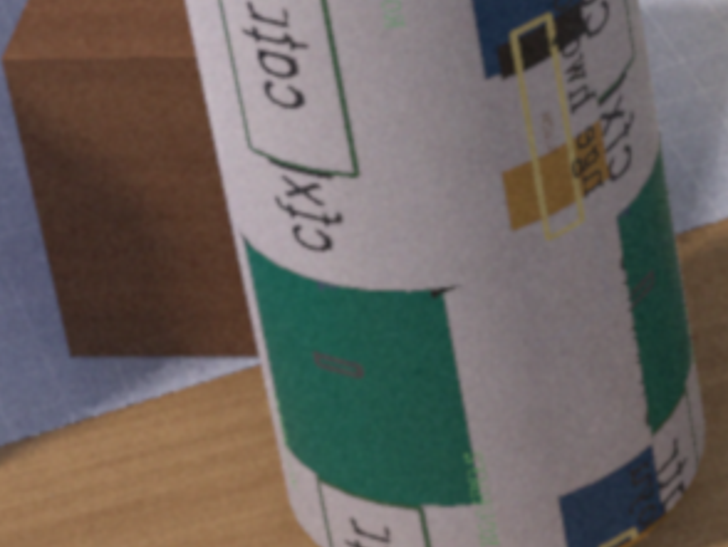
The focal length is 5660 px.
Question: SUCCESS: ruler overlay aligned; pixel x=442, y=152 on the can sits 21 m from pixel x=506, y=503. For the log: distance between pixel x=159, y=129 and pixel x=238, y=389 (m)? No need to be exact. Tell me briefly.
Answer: Approximately 0.05 m.

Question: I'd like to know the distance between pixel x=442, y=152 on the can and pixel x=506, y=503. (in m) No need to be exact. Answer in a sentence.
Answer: It looks closer to 0.07 m, so I'd double-check that 21 m.

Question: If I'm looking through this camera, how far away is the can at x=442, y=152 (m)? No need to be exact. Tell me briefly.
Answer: 0.82 m, roughly.

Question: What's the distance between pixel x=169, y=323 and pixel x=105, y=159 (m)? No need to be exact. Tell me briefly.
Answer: Somewhere around 0.03 m.

